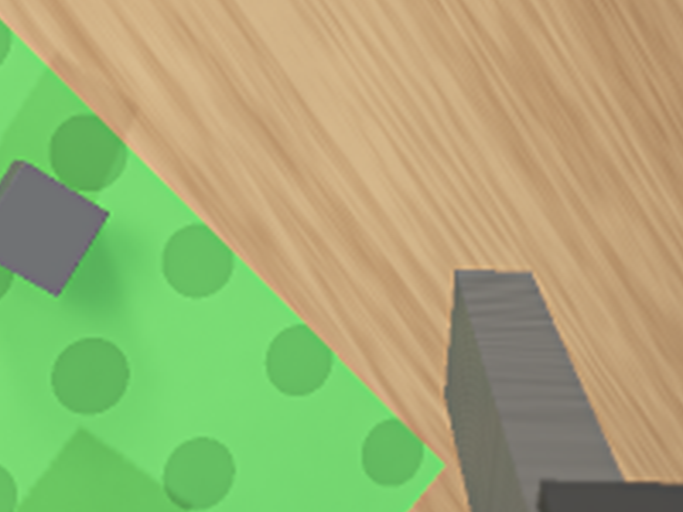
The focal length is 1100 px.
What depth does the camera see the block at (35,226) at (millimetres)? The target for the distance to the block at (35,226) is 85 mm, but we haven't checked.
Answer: Roughly 331 mm from the viewpoint.
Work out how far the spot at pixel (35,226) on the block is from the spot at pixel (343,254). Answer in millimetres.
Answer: Approximately 119 mm.
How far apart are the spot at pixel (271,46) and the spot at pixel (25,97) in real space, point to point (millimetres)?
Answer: Just about 87 mm.
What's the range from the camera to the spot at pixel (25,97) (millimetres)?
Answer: Somewhere near 356 mm.
